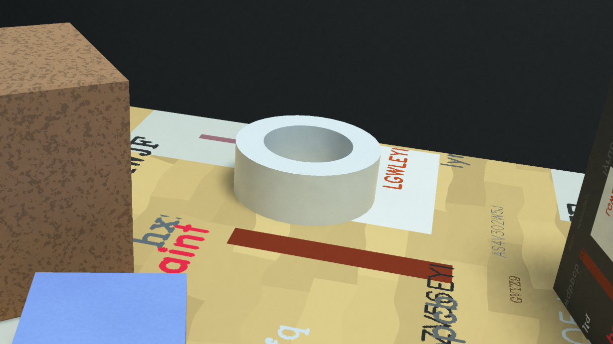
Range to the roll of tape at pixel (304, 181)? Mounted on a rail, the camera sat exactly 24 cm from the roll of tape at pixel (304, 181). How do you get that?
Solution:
Depth = 24.0 cm (as stated)
There's nothing to calculate: the depth is 24.0 cm.
